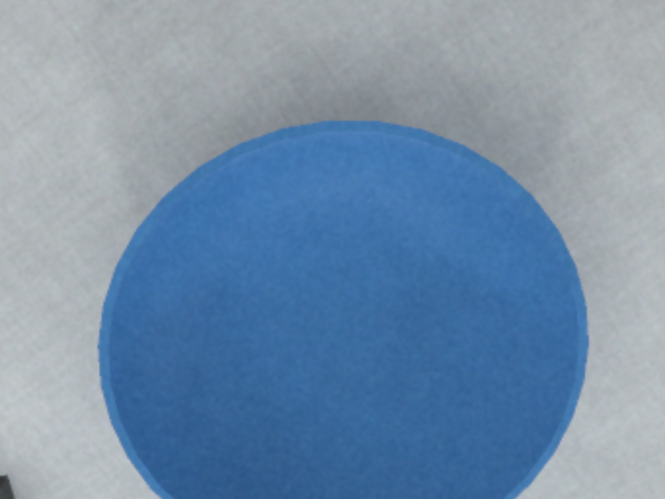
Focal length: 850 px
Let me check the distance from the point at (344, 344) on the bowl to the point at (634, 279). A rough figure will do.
About 10 centimetres.
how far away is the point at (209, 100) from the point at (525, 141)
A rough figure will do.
About 10 centimetres.
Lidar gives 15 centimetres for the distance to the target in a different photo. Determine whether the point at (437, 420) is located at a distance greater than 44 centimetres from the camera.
No.
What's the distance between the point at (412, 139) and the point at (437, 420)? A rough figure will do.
About 11 centimetres.
